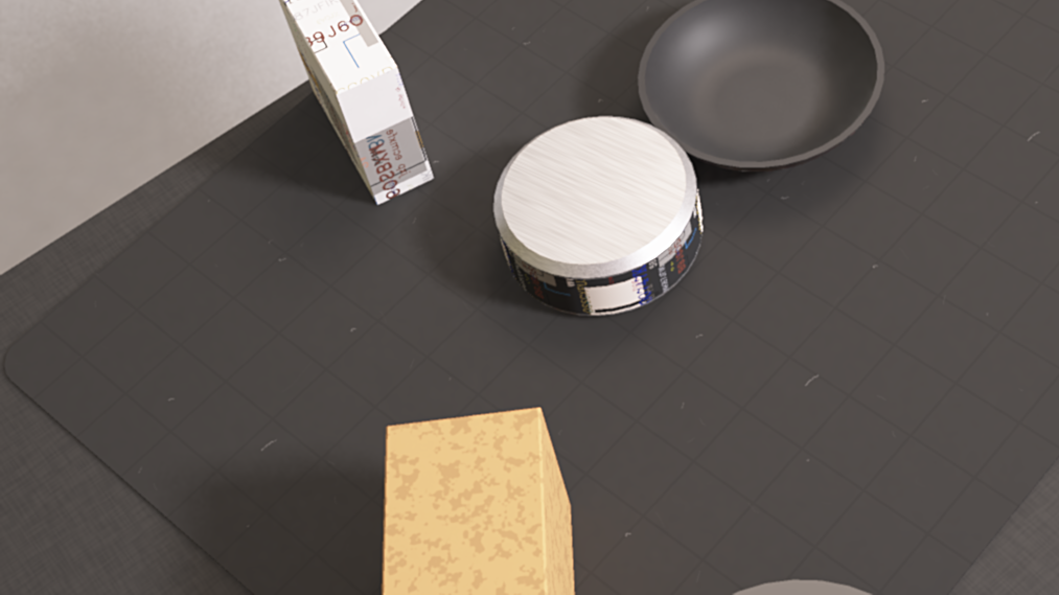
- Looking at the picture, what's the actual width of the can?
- About 8.3 cm.
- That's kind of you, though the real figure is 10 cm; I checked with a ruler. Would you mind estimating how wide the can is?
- 10 cm.
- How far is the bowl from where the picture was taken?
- About 102.4 cm.
